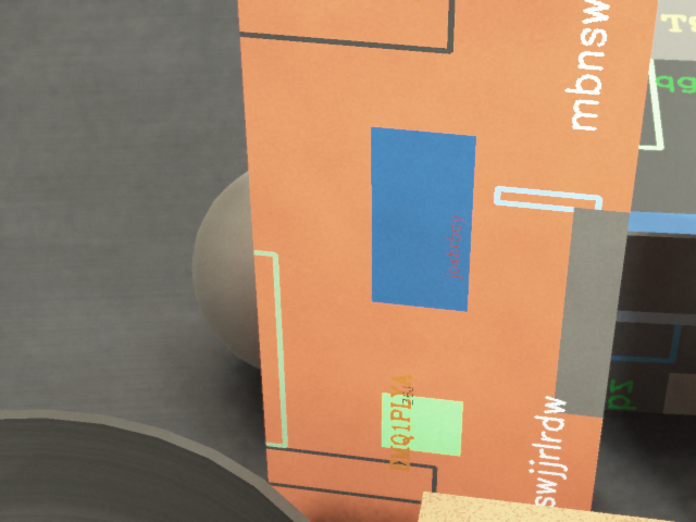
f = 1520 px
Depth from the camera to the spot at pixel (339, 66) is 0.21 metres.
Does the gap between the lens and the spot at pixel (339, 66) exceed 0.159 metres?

yes

